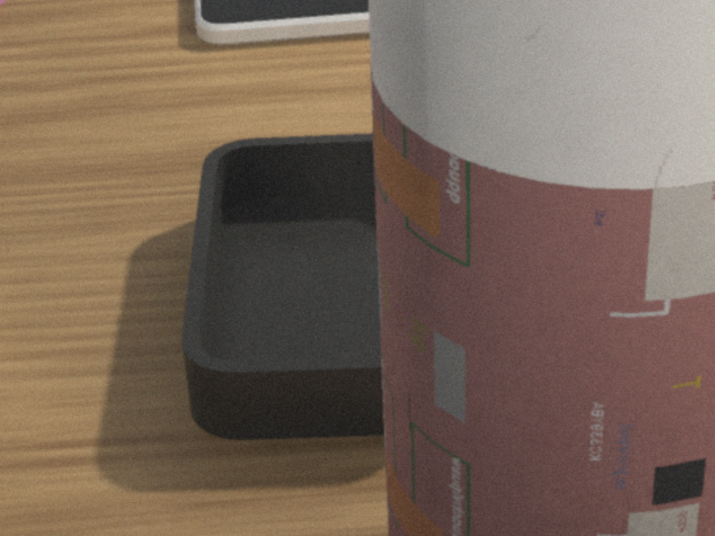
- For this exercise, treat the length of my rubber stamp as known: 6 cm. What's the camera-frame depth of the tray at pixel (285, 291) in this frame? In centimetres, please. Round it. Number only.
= 46
